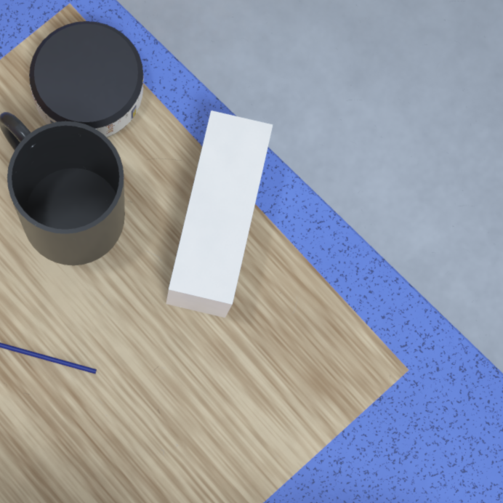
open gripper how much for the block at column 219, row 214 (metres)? approximately 0.045 meters
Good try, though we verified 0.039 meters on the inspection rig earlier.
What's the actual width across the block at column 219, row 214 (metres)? 0.039 meters
